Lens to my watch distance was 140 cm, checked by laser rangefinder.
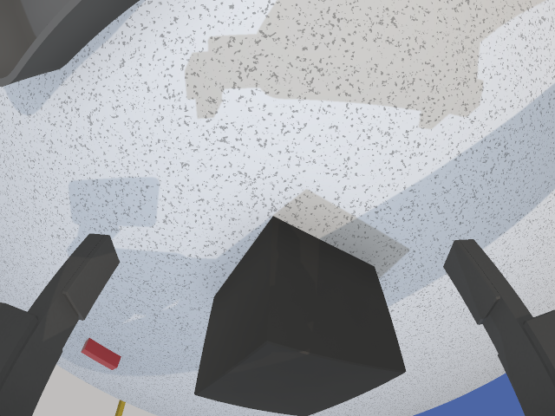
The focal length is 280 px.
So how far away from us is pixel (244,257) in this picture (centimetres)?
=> 19.4 cm.
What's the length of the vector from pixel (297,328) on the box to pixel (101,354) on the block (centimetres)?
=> 35.9 cm.
